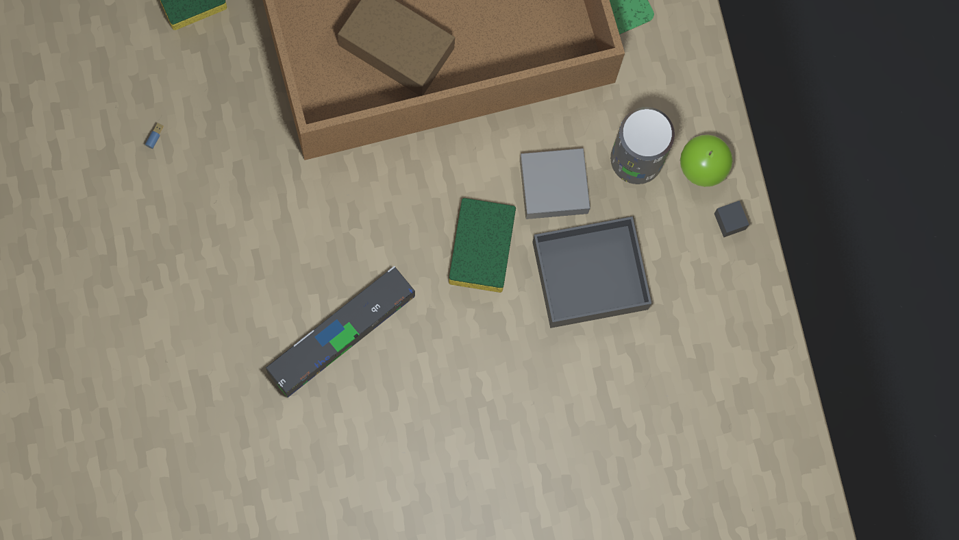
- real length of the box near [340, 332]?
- 0.2 metres
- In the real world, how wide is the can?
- 0.06 metres
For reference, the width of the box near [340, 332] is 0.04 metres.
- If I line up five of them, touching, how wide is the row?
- 0.2 metres
